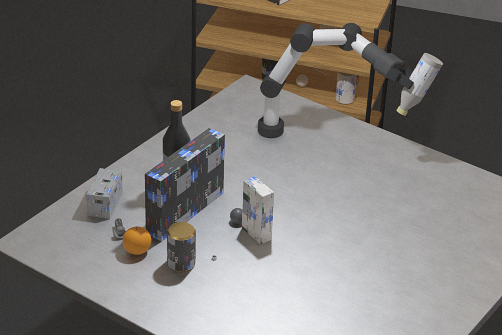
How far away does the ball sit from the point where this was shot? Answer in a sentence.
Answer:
Relative to the camera, the ball sits at a depth of 3.36 meters.
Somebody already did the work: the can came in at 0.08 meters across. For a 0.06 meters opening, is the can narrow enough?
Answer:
No.
